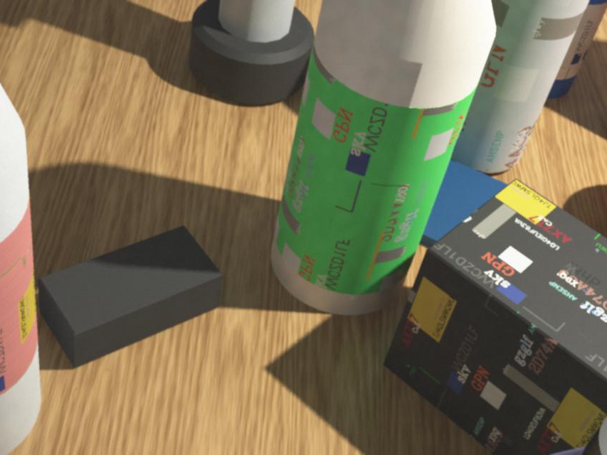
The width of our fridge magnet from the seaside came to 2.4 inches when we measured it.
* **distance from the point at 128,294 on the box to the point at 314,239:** 3.3 inches
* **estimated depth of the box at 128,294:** 15.5 inches
